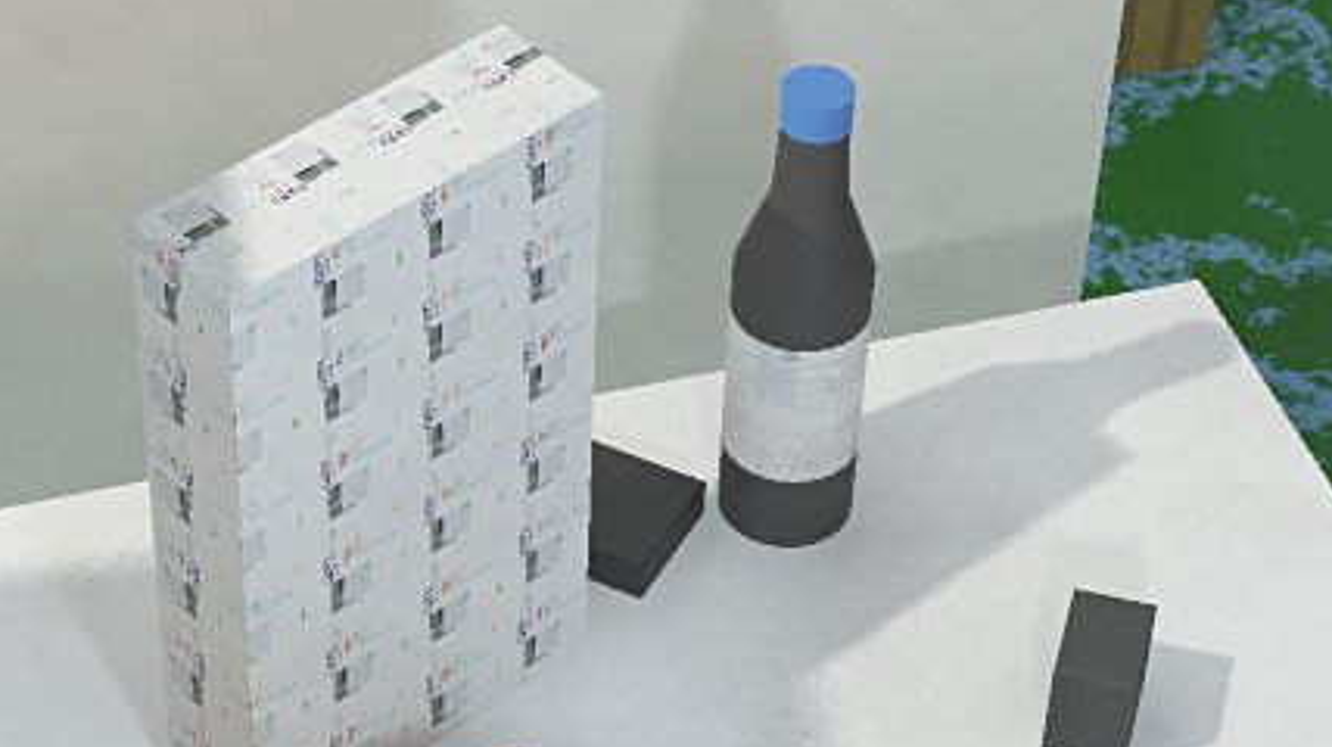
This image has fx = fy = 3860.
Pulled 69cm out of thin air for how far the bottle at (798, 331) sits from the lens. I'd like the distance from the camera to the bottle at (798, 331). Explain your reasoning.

True span ≈ 5.8 cm
Endpoints: (729, 301), (869, 311)
Span in the image = √((869 - 729)² + (311 - 301)²) = 140 px
Distance = focal length × true span / span in the image = 3860 × 5.8 / 140 = 159.9 cm
